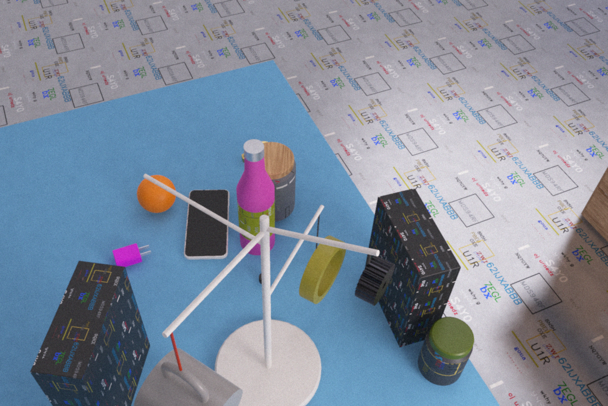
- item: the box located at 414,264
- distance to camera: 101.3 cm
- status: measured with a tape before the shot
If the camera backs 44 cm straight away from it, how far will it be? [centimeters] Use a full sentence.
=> It works out to 145.3 cm.
